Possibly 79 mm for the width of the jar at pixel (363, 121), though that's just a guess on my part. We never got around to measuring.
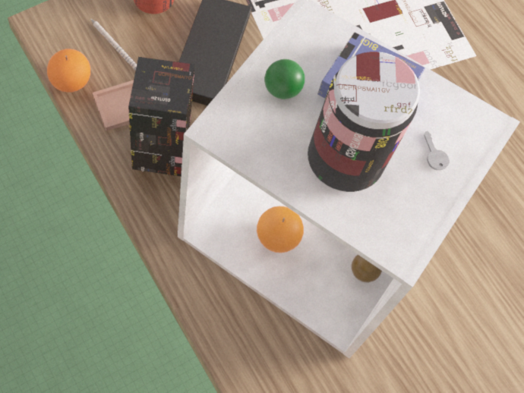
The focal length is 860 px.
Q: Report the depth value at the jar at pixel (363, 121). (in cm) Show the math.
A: True size ≈ 7.6 cm
Edge pixels: (324, 102), (400, 140)
Size in pixels = √((400 - 324)² + (140 - 102)²) = 85 px
Distance from the camera = focal length × true size / size in pixels = 860 × 7.6 / 85 = 76.9 cm
